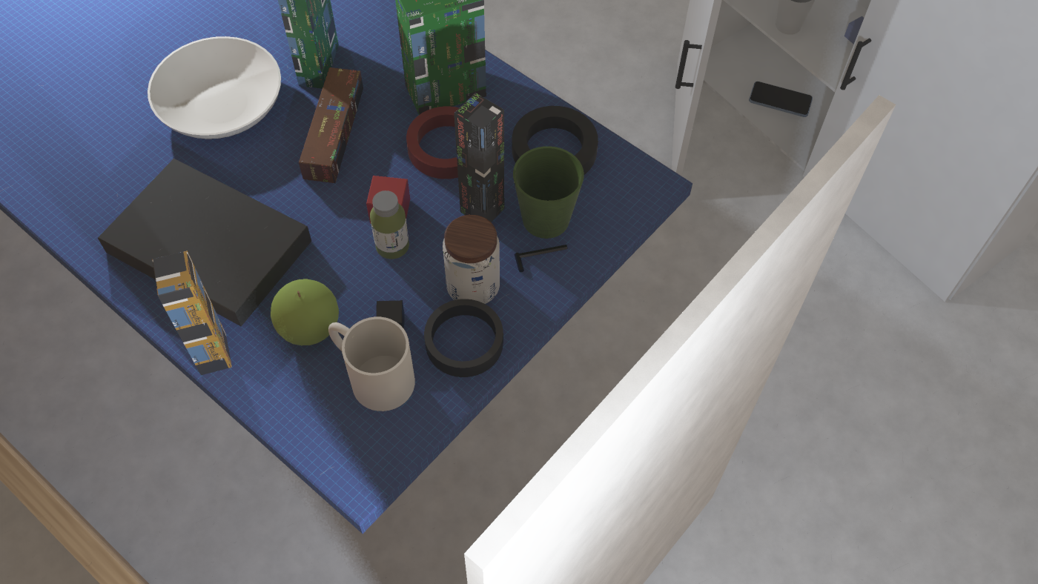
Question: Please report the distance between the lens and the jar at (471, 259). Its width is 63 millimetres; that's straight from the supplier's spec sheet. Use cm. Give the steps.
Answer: Real span ~ 6.3 cm, as given
Opposite edges: (444, 259), (499, 259)
Span in the image = 499 - 444 = 55 px
Focal length ~ 1060 px
Depth = focal length * real span / span in the image = 1060 * 6.3 / 55 = 121.4 cm
